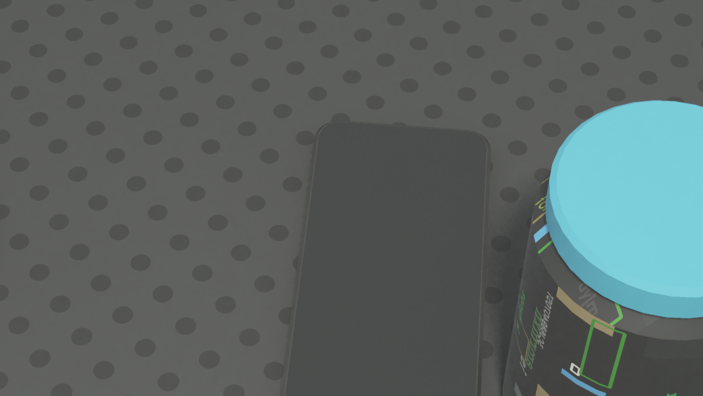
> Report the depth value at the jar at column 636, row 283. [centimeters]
44.7 centimetres.
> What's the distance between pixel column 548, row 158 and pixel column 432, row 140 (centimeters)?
5 centimetres.
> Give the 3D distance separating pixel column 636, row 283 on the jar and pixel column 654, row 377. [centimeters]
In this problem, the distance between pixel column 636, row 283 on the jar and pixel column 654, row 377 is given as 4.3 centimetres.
4.3 centimetres.
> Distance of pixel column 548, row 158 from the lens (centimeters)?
64.2 centimetres.
